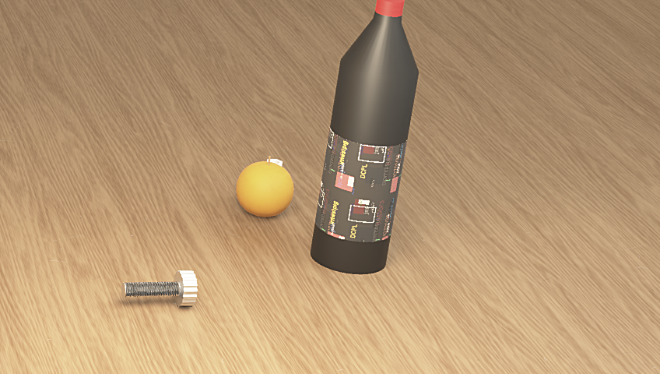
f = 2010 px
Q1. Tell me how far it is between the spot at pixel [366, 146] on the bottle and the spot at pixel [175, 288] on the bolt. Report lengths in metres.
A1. 0.27 m

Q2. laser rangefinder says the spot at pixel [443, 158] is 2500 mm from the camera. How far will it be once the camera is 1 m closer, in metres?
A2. 1.5 m

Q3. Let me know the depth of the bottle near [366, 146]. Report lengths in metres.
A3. 2.07 m

